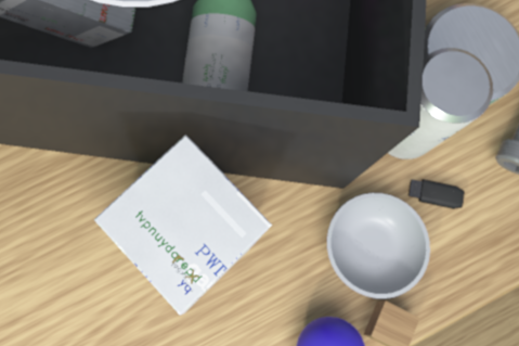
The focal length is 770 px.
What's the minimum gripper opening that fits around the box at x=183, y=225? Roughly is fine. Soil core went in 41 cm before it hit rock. 7 cm.
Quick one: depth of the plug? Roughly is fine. 62 cm.
